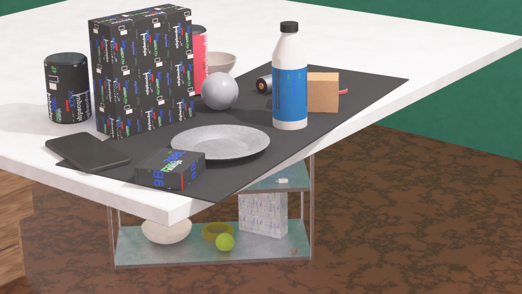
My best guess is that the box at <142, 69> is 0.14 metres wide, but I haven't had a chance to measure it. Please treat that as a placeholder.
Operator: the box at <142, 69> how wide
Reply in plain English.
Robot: The box at <142, 69>: about 0.17 metres.
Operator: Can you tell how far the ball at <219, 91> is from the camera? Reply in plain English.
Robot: About 1.73 metres from the camera.
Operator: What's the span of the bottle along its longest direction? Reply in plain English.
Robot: I'd put the bottle at 0.18 metres.
